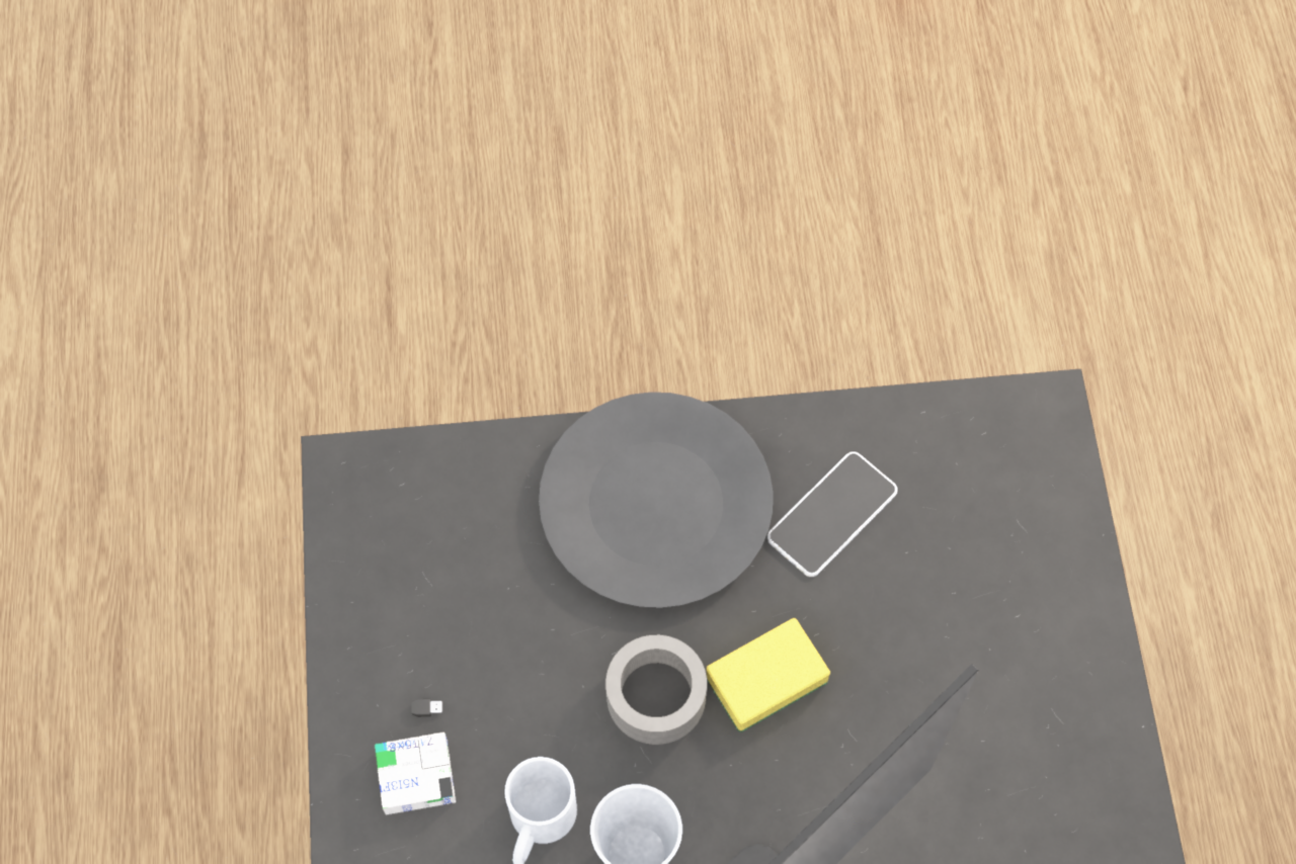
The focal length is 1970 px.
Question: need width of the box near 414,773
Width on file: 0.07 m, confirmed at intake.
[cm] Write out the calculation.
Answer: True size ≈ 7.0 cm (from the question)
So the width is 7.0 cm.
